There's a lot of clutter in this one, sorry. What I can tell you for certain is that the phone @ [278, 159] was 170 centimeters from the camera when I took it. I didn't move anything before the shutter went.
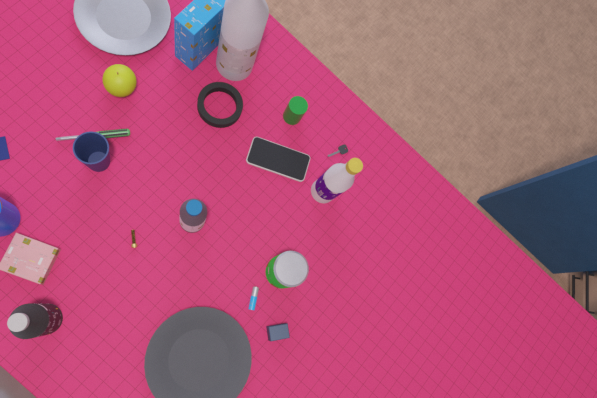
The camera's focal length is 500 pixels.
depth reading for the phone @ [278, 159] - 170 centimeters
